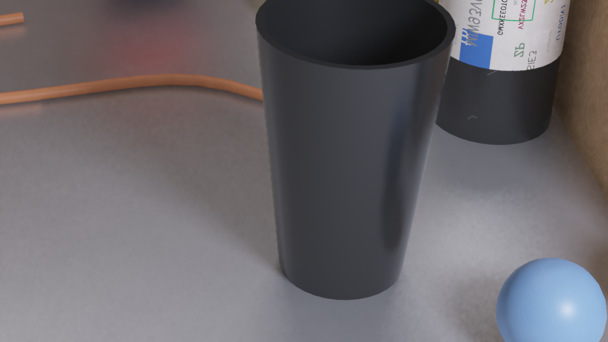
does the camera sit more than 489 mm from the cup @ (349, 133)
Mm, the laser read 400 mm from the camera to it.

nope

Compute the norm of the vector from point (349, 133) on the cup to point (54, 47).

roughly 249 mm

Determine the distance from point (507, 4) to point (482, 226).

roughly 92 mm

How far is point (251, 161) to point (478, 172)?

roughly 96 mm

